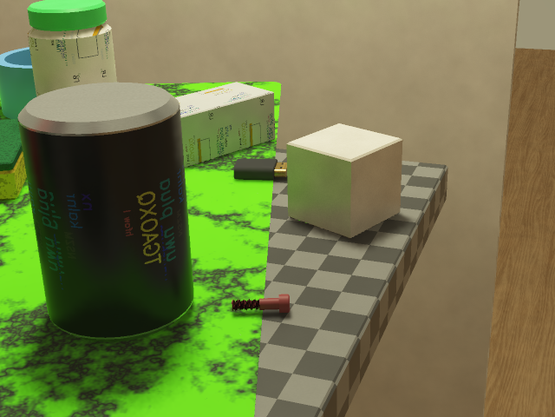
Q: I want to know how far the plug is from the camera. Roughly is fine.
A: approximately 23 in
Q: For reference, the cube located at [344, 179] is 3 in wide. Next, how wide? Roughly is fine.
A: 3 in
